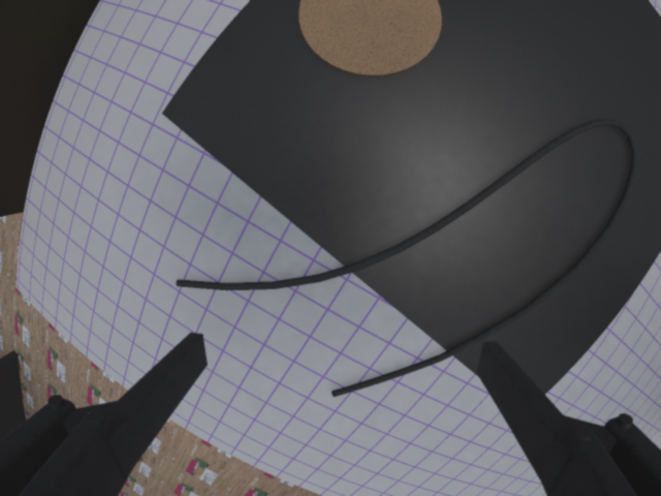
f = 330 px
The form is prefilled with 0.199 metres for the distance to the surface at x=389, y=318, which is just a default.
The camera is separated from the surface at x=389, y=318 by 0.219 metres.
